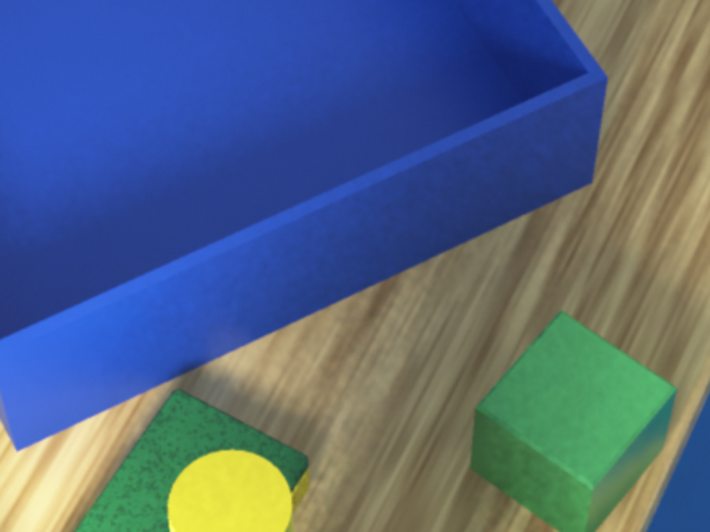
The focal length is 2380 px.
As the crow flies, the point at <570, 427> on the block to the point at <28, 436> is 210 mm.
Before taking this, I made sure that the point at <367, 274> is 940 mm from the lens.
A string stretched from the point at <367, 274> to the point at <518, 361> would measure 93 mm.
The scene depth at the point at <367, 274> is 940 mm.
